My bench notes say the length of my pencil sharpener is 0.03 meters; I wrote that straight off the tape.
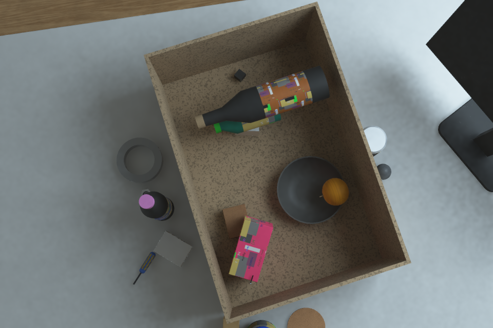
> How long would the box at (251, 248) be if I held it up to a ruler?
The longest visible dimension of the box at (251, 248) is 0.14 meters.
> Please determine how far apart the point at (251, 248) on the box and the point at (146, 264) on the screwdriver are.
The Euclidean distance from the point at (251, 248) on the box to the point at (146, 264) on the screwdriver measures 0.27 meters.
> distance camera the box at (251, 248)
The camera sees the box at (251, 248) at a depth of 1.3 meters.
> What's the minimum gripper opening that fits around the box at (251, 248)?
The box at (251, 248) measures 0.07 meters across.
